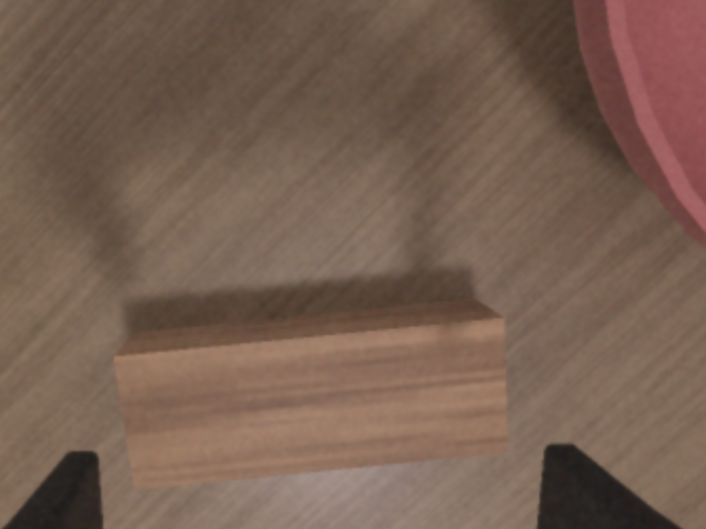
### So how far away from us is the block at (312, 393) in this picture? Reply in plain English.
The camera is separated from the block at (312, 393) by 16 centimeters.

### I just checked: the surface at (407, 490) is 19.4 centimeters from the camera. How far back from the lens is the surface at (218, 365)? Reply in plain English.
The distance between the lens and the surface at (218, 365) is 15.5 centimeters.

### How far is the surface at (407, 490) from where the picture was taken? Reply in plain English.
The range from the camera to the surface at (407, 490) is 19.4 centimeters.

